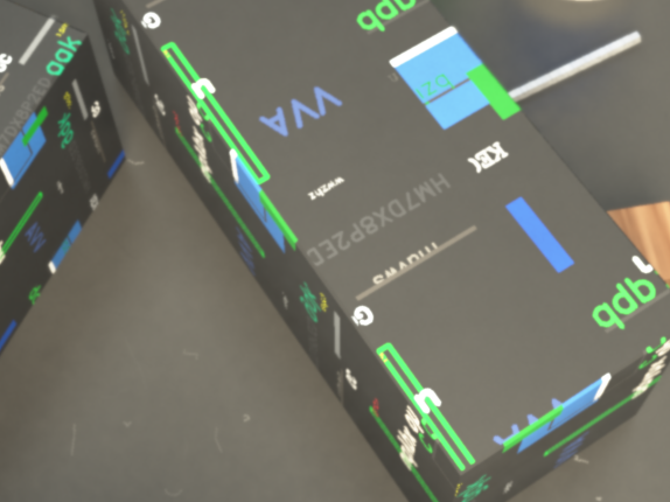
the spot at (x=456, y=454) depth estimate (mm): 301
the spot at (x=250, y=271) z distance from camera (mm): 401
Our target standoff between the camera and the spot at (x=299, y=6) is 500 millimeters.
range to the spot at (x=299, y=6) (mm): 355
